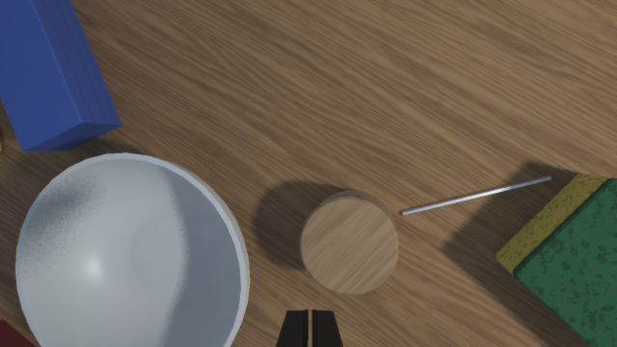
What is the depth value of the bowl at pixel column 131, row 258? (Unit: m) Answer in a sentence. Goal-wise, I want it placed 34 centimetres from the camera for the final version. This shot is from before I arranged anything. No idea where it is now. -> The distance between the lens and the bowl at pixel column 131, row 258 is 0.299 m.
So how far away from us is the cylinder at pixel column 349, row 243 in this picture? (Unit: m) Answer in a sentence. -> The distance from the camera to the cylinder at pixel column 349, row 243 is 0.24 m.
